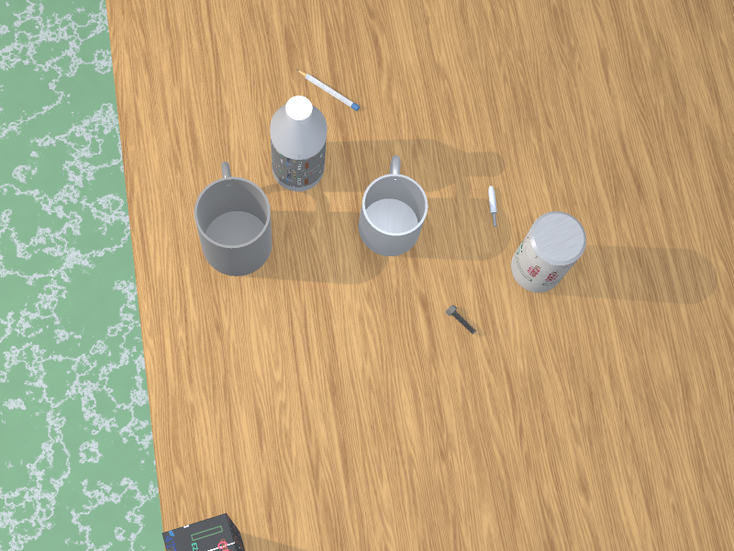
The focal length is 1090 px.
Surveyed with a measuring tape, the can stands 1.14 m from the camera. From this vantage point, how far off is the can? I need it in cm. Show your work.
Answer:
Distance from the camera ≈ 114.0 cm (from the question)
So the depth is 114.0 cm.
